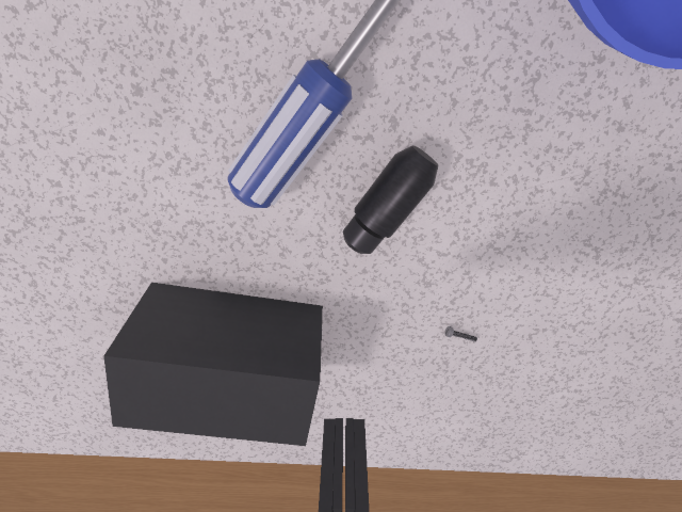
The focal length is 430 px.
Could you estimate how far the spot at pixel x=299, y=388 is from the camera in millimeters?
182 mm
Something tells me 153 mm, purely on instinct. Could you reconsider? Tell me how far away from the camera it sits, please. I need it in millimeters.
182 mm
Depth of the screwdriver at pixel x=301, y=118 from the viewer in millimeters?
156 mm
